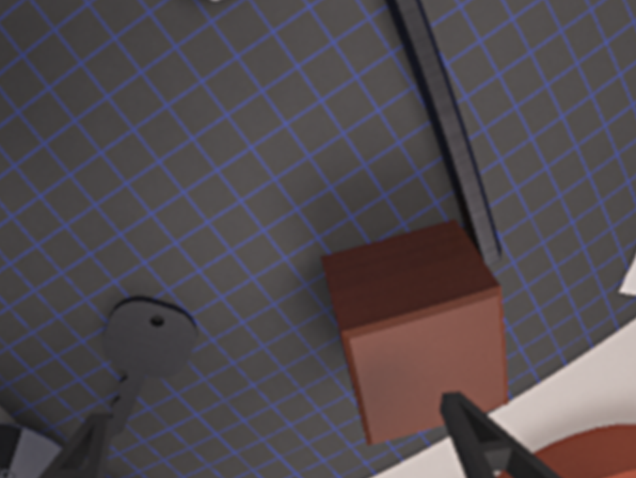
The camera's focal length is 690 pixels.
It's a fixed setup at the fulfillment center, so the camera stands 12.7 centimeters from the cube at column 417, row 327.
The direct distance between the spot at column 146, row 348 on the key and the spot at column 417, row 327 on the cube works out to 6.5 centimeters.
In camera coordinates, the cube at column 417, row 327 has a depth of 12.7 centimeters.
